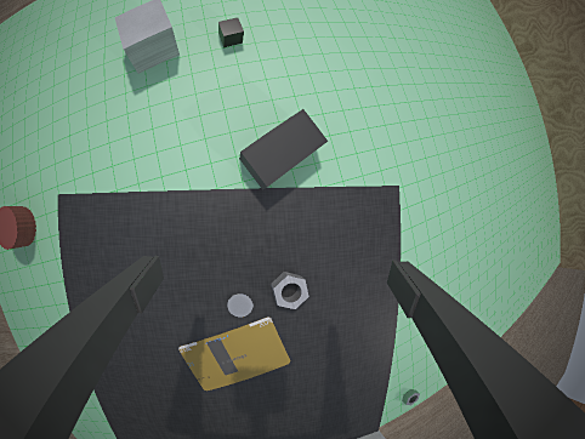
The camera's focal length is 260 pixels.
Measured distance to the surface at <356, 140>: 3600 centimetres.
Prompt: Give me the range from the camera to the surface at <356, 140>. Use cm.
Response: About 22.1 centimetres, going by the photo. Is 3600 centimetres a typo?

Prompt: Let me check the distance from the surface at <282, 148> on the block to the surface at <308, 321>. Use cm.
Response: ~14.8 centimetres

